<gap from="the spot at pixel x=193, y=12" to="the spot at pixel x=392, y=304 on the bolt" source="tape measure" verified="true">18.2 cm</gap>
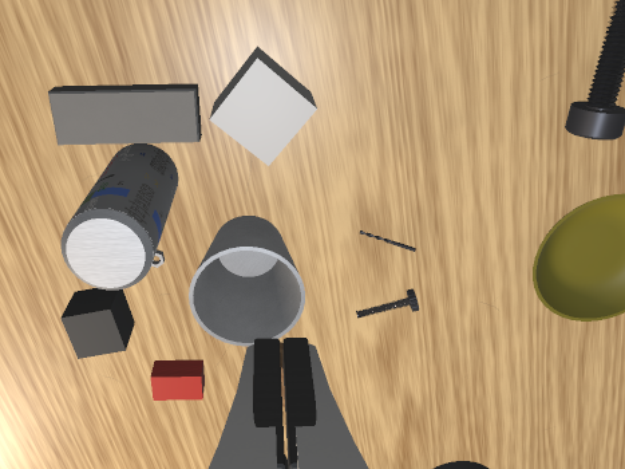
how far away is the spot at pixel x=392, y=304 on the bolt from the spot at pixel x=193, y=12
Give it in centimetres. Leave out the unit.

18.2

